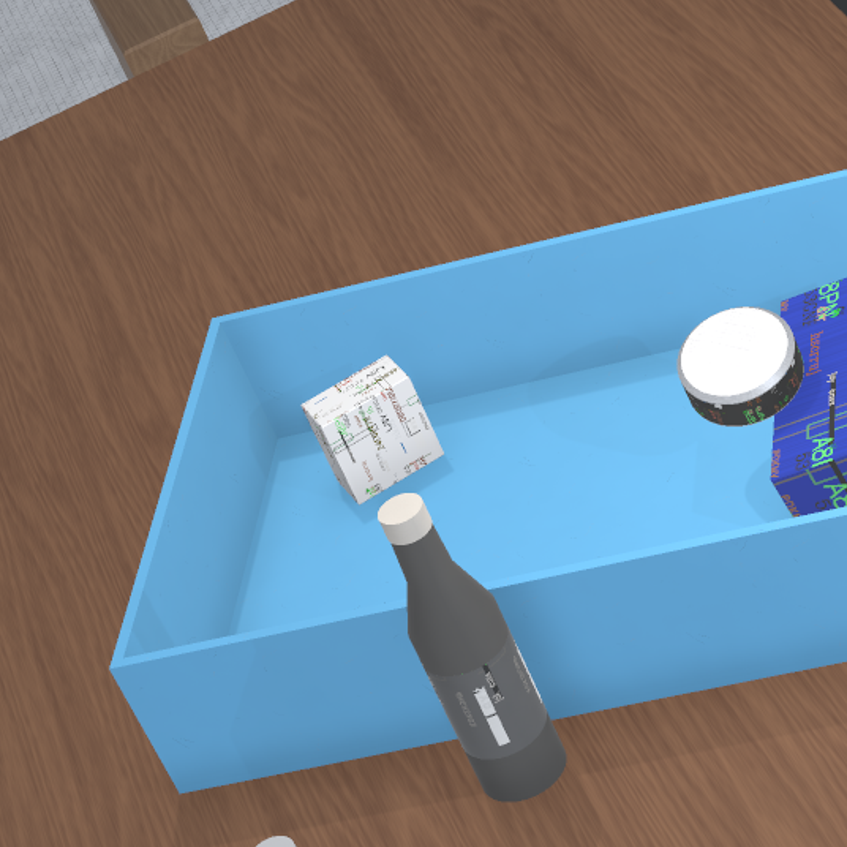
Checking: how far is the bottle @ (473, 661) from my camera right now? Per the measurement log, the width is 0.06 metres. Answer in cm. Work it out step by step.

Real size ≈ 6.0 cm, as given
Edge pixels: (422, 666), (507, 626)
Size in pixels = √((507 - 422)² + (666 - 626)²) = 94 px
Focal length ≈ 3250 px
Distance = focal length × real size / size in pixels = 3250 × 6.0 / 94 = 207.4 cm
